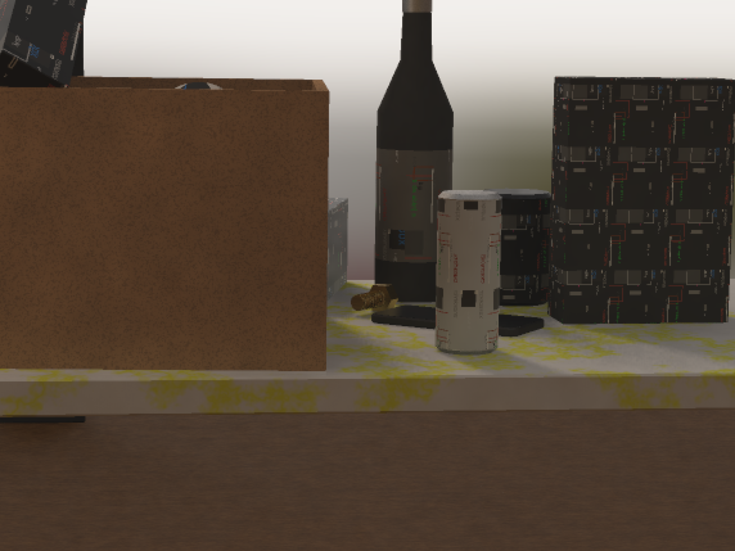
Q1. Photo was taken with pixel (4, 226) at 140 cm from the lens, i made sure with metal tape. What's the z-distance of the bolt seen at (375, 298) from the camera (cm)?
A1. 171 cm

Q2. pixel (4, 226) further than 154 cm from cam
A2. no

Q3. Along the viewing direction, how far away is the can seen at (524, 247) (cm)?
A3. 176 cm

